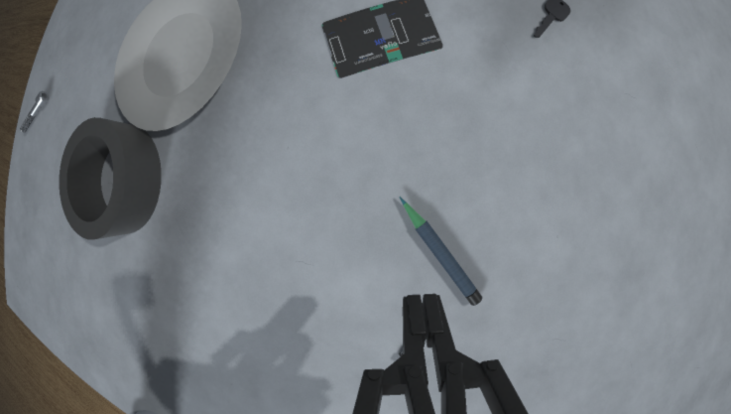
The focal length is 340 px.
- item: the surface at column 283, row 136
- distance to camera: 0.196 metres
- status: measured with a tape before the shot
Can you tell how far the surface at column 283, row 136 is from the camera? 0.196 metres.
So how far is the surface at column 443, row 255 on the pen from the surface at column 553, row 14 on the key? 0.17 metres.
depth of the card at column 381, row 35 0.186 metres.
